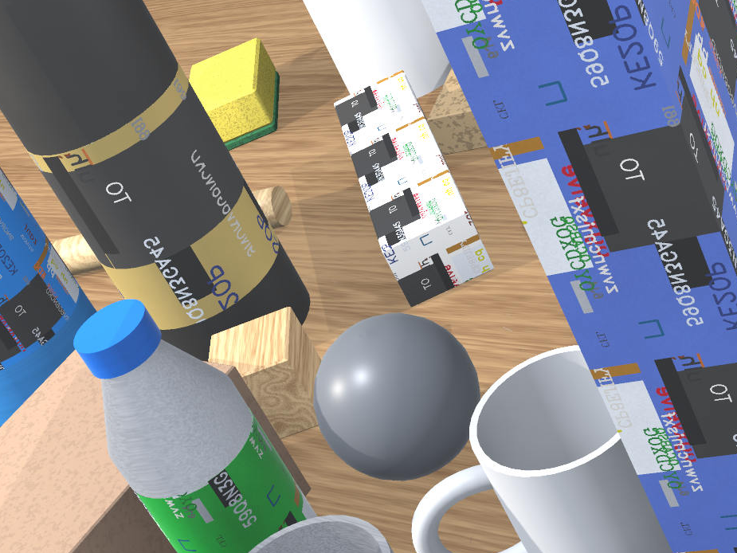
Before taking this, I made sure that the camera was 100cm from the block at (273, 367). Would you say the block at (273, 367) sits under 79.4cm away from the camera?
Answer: Nope.
